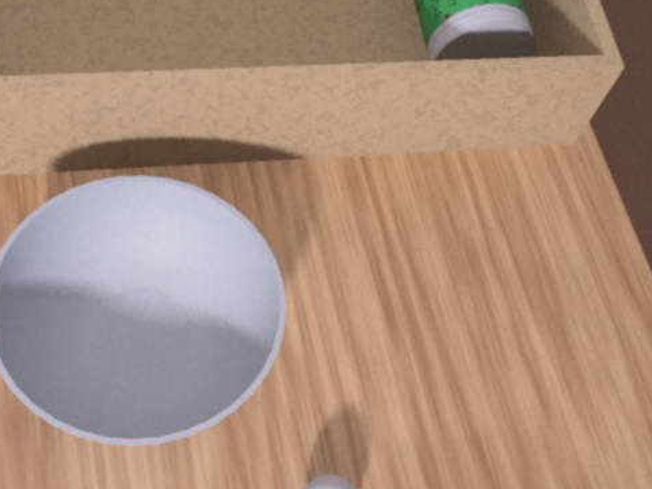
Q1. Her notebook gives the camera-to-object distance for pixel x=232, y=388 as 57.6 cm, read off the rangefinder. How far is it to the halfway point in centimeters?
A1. 28.8 centimetres.

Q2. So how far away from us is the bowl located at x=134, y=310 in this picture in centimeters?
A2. Around 61.8 centimetres.

